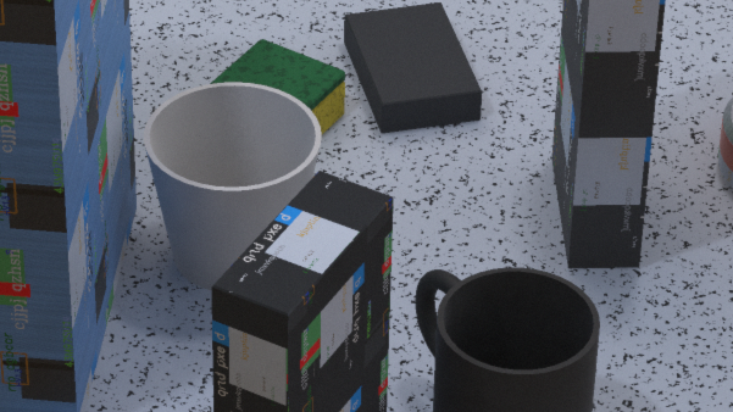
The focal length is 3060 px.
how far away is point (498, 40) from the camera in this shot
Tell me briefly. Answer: Roughly 1.75 m.
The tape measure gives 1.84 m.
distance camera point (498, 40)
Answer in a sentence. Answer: The depth is 1.84 m.
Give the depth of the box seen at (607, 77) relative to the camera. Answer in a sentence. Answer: The depth is 1.59 m.
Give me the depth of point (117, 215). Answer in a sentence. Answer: It's 1.64 m away.
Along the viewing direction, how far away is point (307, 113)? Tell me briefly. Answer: Depth: 1.64 m.
